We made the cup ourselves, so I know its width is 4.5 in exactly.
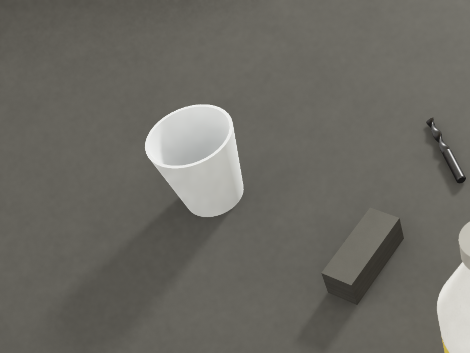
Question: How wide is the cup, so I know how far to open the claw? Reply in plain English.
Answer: The width across the cup works out to 4.5 in.

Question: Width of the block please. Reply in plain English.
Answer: Measured across, the block comes to 1.7 in.

